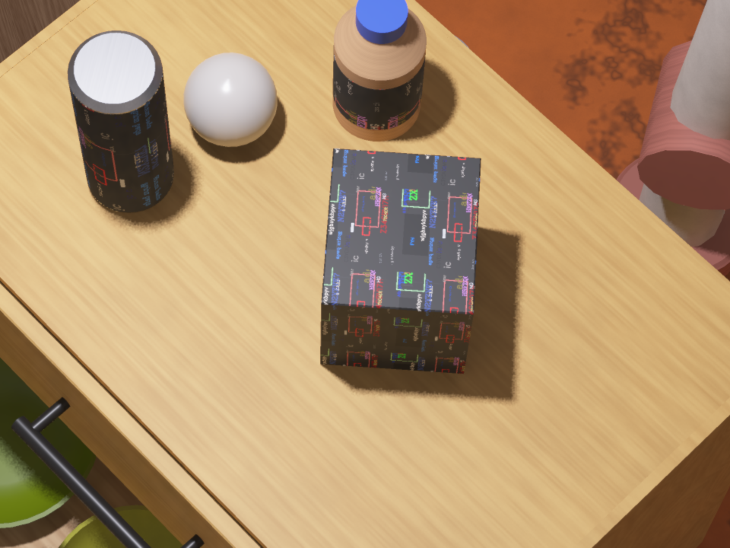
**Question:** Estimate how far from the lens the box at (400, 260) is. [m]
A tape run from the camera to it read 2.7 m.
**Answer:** 2.7 m

